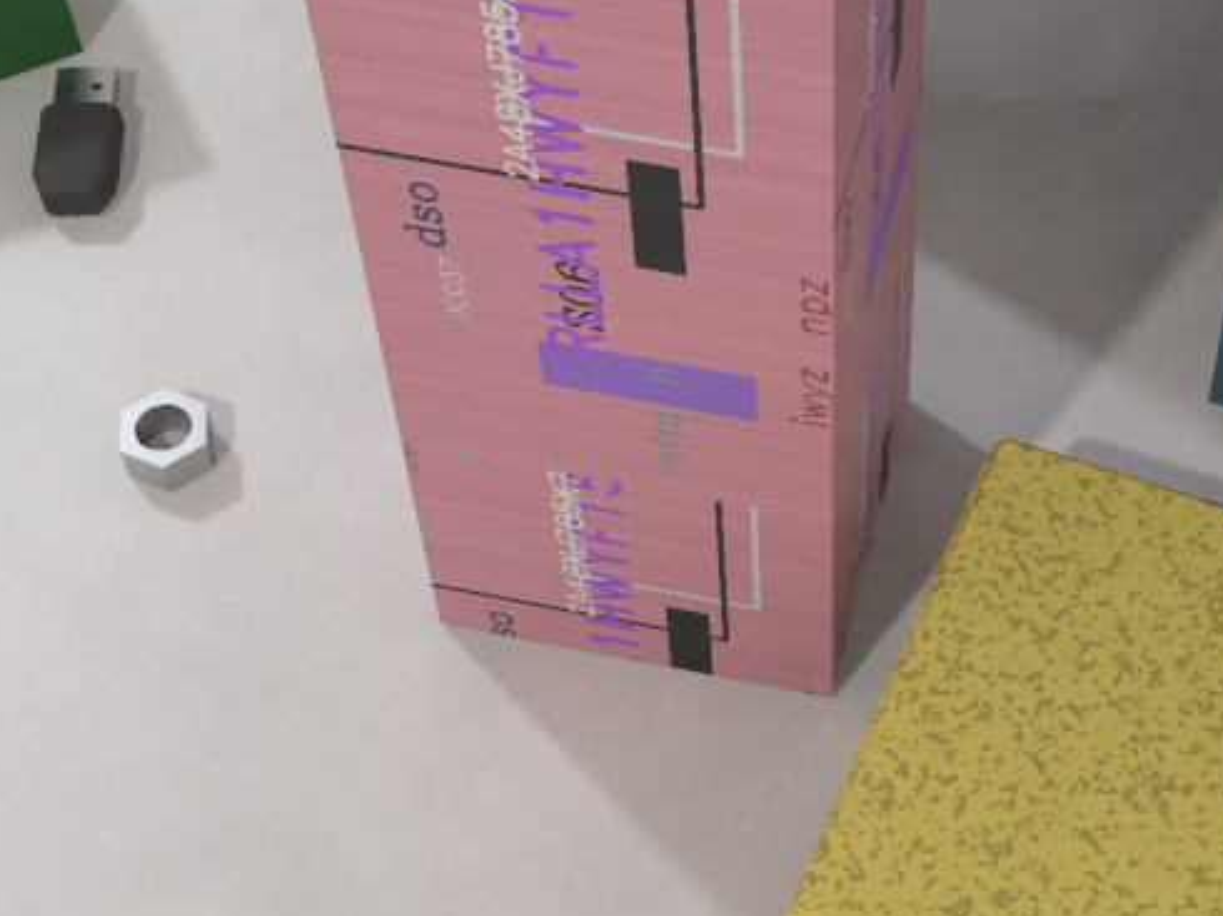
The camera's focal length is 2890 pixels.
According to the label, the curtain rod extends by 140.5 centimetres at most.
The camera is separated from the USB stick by 57.7 centimetres.
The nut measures 1.7 centimetres across.
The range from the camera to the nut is 55 centimetres.
